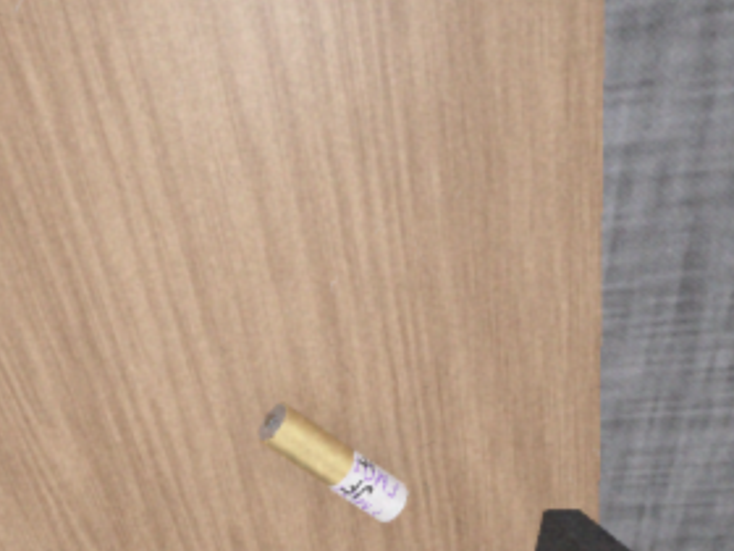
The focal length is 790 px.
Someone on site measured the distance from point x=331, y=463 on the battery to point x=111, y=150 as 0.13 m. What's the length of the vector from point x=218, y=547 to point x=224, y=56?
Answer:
about 0.196 m
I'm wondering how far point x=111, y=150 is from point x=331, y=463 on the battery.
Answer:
0.13 m
